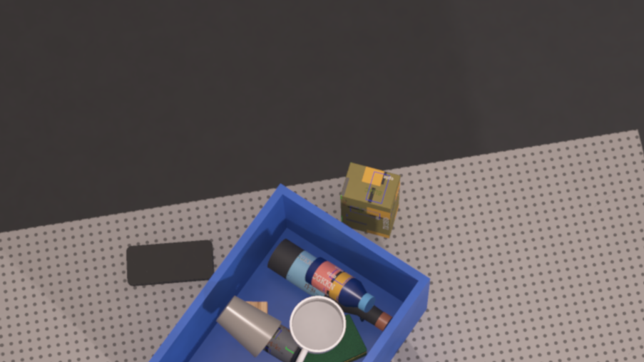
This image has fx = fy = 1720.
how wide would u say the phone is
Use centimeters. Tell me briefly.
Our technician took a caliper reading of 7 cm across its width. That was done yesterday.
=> The answer is 7 cm.
